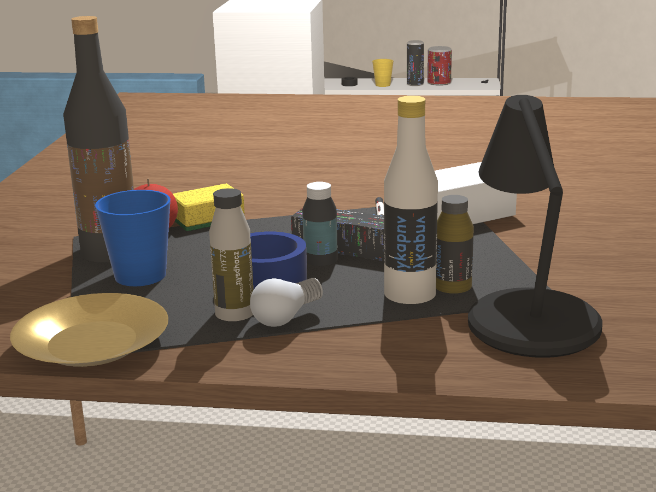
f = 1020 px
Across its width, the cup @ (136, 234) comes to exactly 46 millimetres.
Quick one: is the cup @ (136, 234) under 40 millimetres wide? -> No
